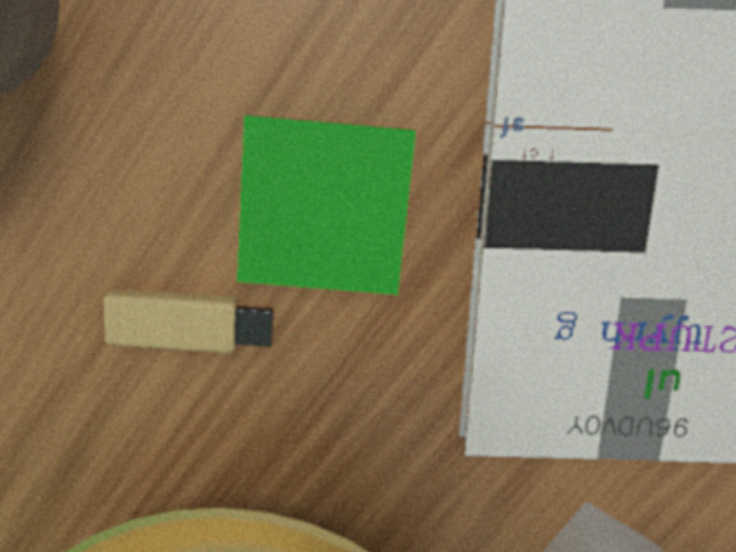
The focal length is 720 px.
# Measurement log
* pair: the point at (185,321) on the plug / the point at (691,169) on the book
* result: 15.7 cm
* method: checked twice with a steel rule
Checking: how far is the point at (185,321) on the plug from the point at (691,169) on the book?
15.7 cm
